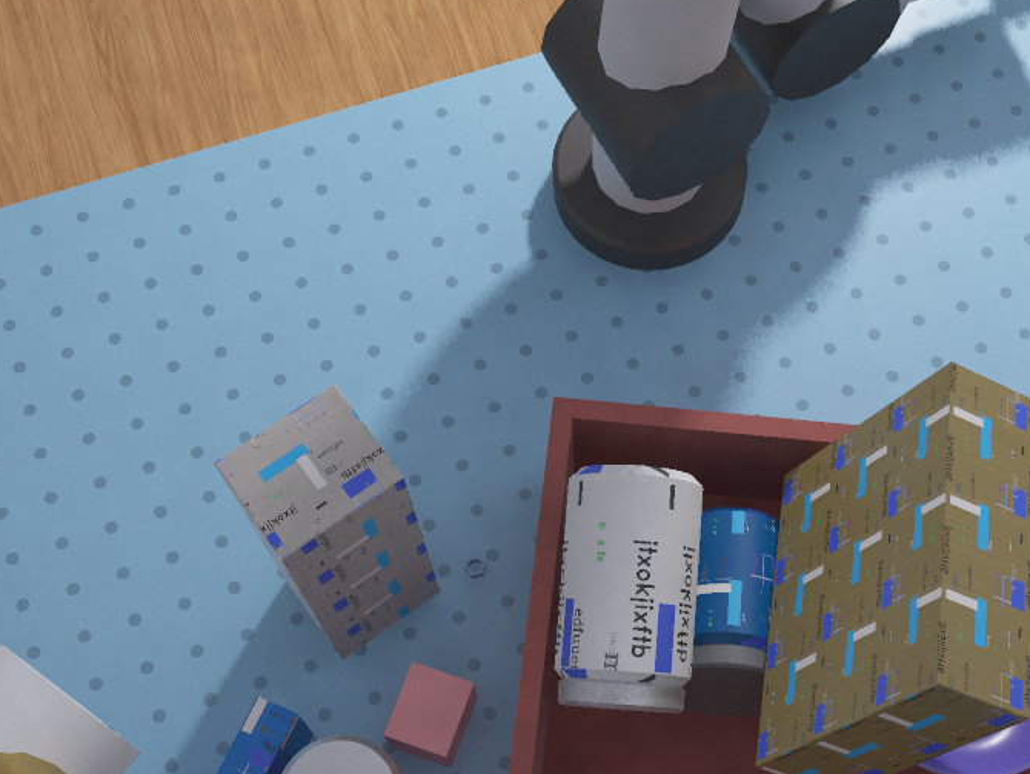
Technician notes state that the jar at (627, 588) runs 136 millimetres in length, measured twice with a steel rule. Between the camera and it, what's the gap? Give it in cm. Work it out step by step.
Real span = 13.6 cm (given)
Opposite edges: (620, 708), (637, 465)
Span in the image = √((637 - 620)² + (708 - 465)²) = 244 px
Focal length ≈ 1710 px
Depth = focal length · real span / span in the image = 1710 · 13.6 / 244 = 95.3 cm
